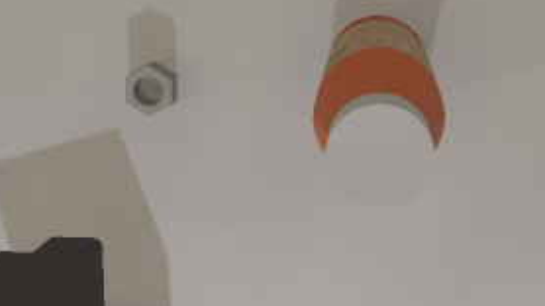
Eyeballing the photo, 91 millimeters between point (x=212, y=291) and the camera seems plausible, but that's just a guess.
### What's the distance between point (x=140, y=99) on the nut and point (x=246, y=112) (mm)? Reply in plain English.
From point (x=140, y=99) on the nut to point (x=246, y=112) it is 45 millimetres.

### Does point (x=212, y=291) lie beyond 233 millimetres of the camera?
yes

